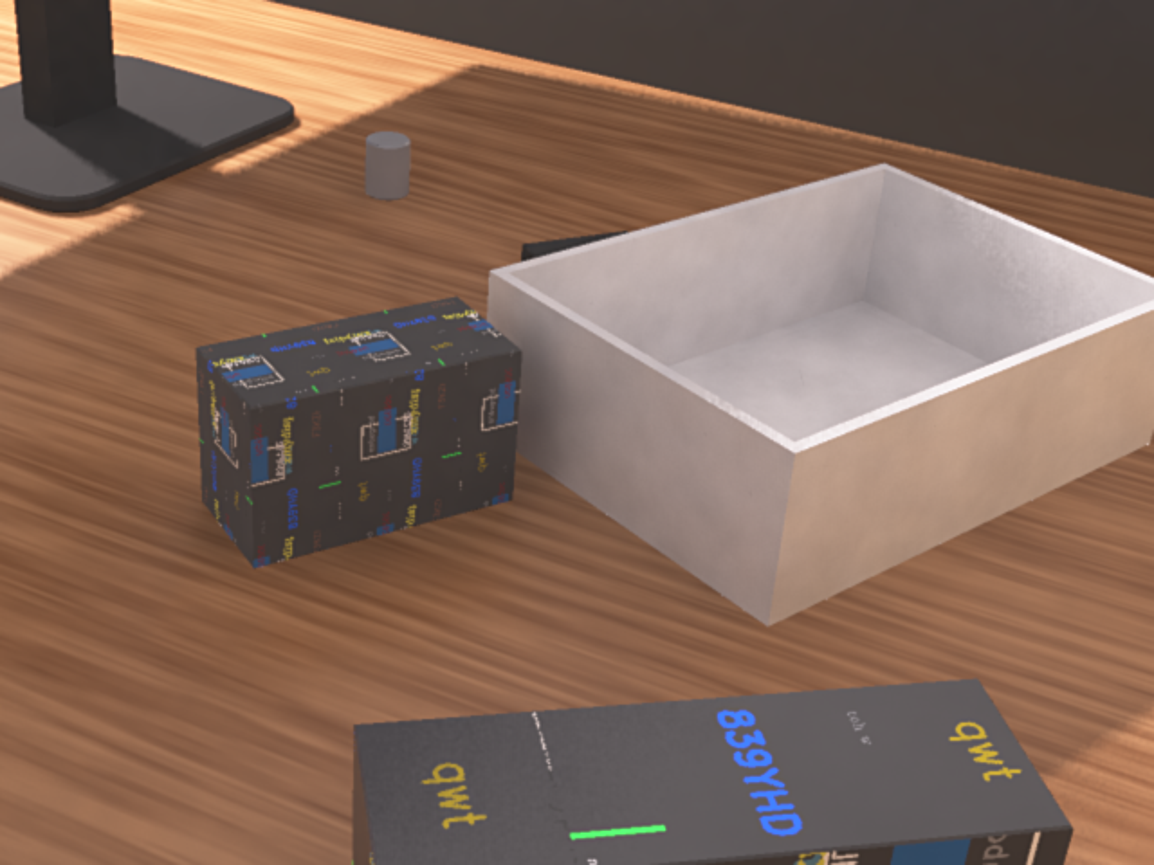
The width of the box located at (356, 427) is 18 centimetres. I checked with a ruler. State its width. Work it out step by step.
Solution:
Real size = 18.0 cm (given)
Answer: 18.0 cm
